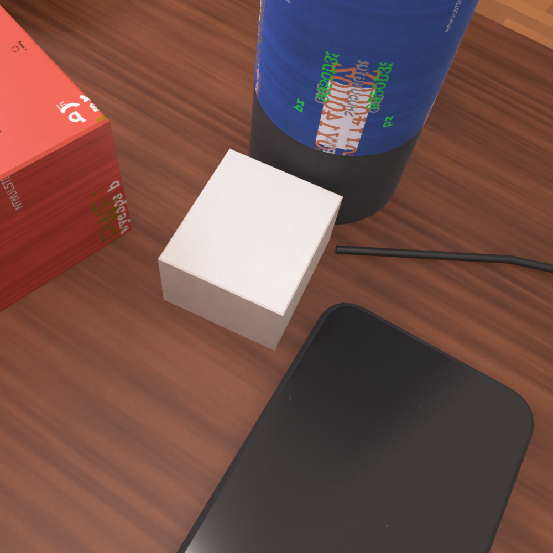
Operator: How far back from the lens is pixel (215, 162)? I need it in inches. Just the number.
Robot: 9.5
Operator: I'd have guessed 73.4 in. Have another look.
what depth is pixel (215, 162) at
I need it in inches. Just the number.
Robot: 9.5
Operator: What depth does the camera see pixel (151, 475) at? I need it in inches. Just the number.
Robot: 7.2
